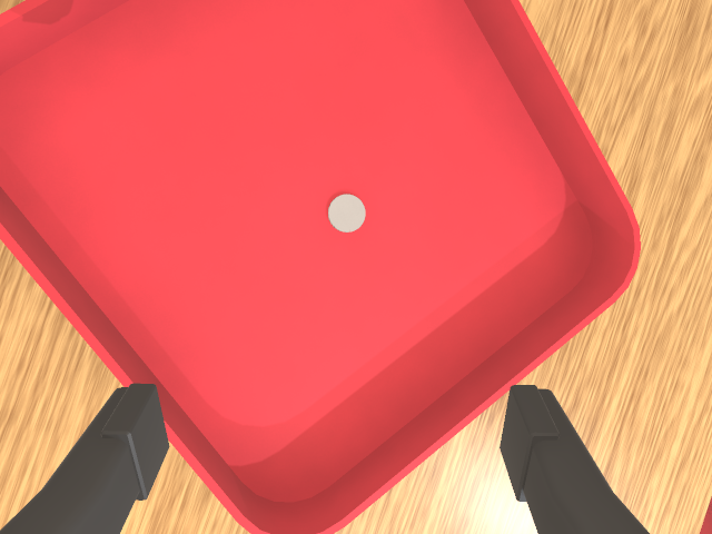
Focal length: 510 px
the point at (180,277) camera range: 26.5 cm.
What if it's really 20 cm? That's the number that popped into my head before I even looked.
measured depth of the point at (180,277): 26.5 cm.
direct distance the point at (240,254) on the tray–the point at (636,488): 30.8 cm.
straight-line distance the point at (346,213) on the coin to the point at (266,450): 13.8 cm.
